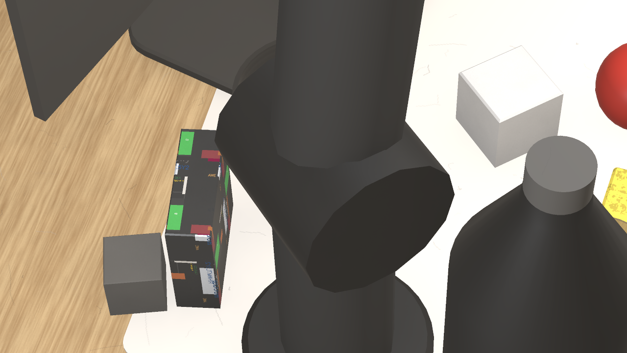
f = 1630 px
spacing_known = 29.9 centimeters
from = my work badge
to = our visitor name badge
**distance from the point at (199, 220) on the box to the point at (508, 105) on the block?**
~22.2 centimeters

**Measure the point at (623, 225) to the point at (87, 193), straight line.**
~36.6 centimeters

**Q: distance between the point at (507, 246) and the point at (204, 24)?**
~48.8 centimeters

